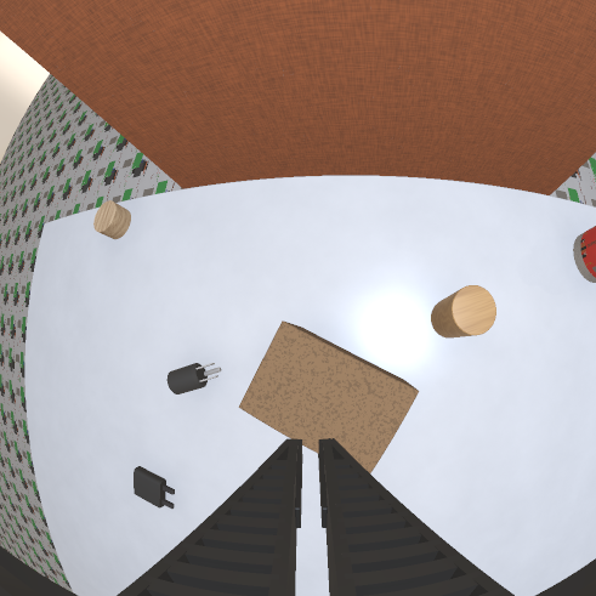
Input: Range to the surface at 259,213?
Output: Somewhere near 0.306 m.
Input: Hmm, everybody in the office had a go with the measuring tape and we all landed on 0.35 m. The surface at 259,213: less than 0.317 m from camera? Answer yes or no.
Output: No.
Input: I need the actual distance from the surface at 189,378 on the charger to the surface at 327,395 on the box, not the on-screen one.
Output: 0.164 m
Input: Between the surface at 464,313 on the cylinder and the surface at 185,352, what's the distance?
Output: I get 0.306 m.
